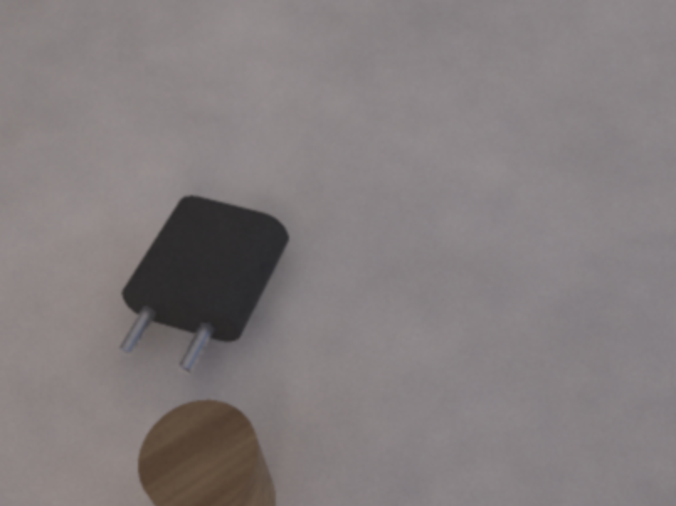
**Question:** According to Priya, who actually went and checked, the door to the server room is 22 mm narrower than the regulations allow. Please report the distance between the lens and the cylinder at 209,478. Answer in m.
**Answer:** 0.183 metres

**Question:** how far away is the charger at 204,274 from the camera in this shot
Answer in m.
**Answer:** 0.235 metres

